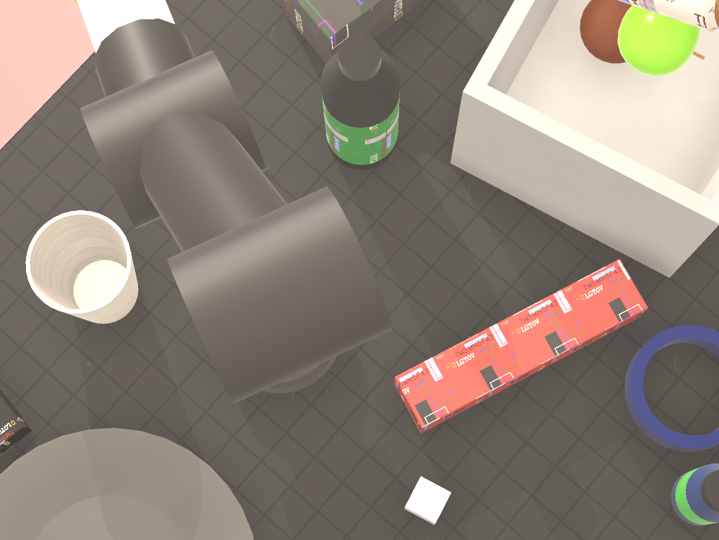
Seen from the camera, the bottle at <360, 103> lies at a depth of 102 cm.
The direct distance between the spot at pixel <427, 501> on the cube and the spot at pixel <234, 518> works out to 15 cm.
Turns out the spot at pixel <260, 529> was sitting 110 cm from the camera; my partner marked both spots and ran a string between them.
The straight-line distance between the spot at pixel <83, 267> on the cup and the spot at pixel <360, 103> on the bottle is 28 cm.
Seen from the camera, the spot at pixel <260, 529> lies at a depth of 110 cm.
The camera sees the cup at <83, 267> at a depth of 114 cm.
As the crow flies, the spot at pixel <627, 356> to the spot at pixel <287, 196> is 30 cm.
